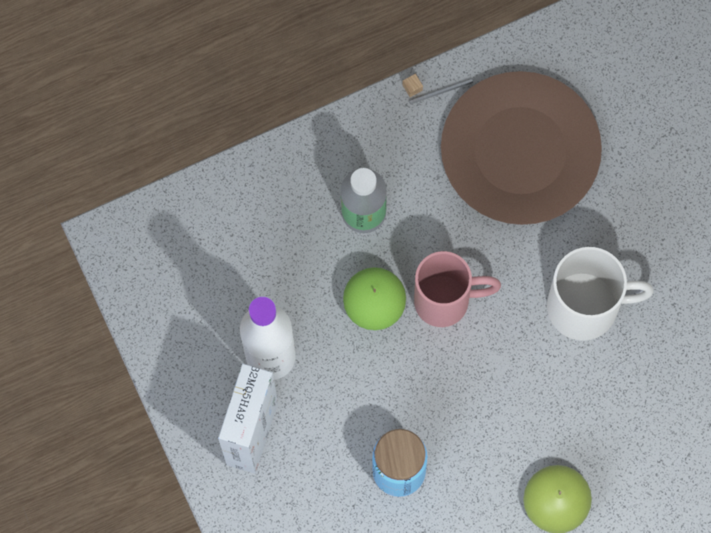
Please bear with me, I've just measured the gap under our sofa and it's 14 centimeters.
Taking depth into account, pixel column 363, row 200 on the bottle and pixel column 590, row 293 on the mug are 31 centimeters apart.
